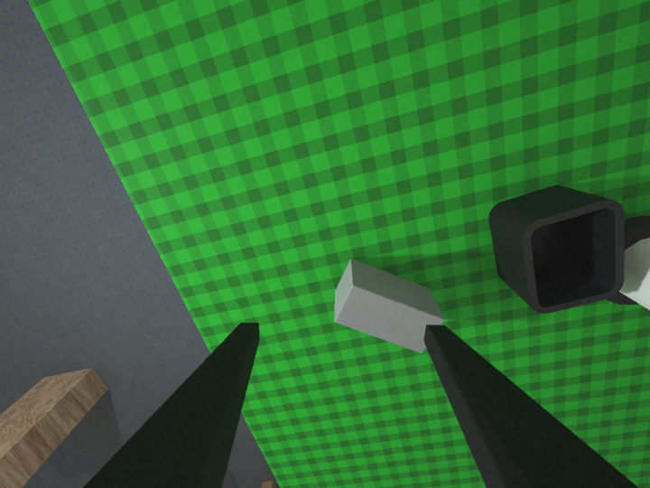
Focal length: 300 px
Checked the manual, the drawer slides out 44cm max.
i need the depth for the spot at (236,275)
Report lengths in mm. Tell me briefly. Close to 331mm.
